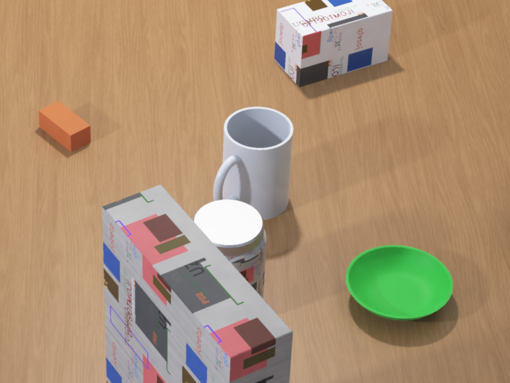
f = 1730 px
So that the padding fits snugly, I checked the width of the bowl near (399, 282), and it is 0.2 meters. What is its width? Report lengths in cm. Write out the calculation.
Real size ≈ 20.0 cm, as given
So the width is 20.0 cm.
